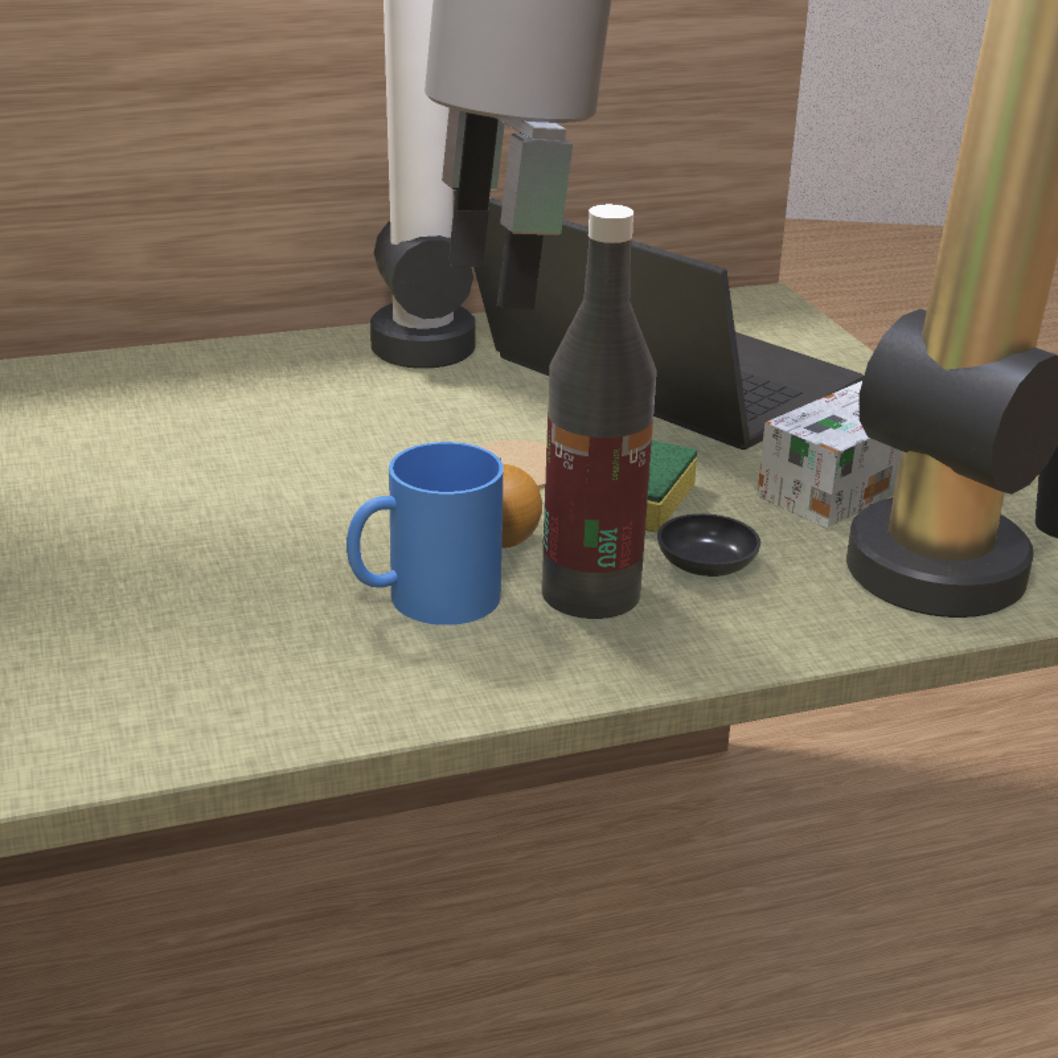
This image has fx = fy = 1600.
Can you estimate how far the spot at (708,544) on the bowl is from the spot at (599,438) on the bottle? about 206 mm
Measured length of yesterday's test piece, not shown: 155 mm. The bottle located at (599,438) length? about 306 mm
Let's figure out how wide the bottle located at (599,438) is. about 74 mm
